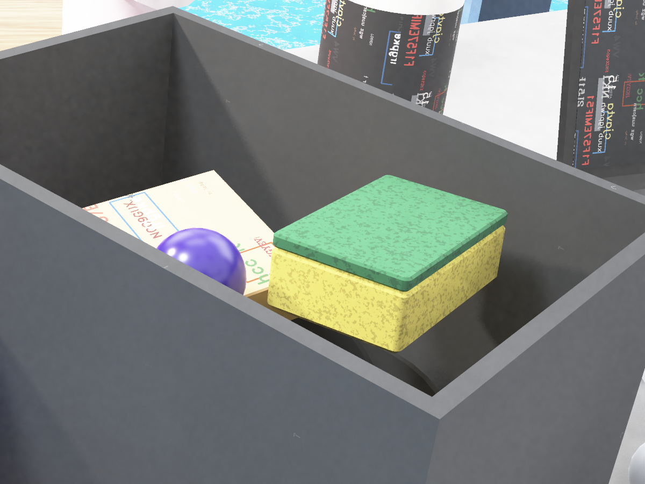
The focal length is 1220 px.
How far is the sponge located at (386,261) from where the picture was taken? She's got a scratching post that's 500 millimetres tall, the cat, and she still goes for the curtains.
Somewhere near 472 millimetres.
